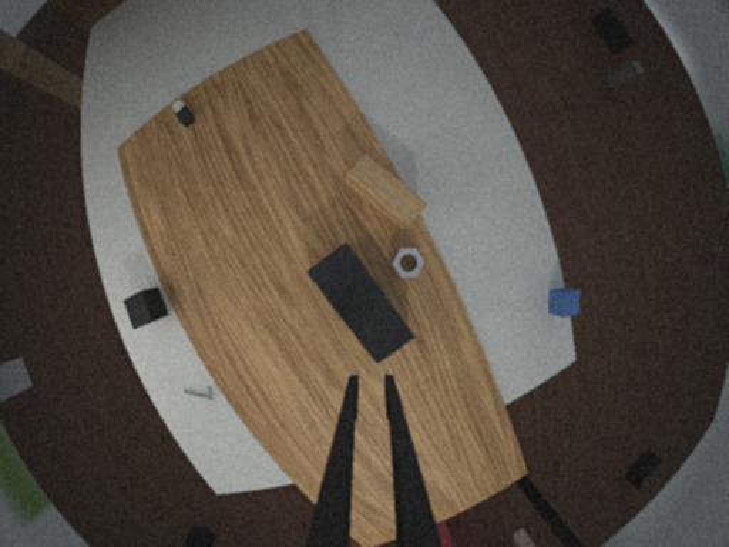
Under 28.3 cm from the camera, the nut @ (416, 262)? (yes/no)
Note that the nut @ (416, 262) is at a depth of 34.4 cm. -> No
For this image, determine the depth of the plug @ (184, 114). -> 30.6 cm
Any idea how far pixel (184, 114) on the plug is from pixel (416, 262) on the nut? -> 38.3 cm
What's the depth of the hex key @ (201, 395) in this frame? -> 35 cm
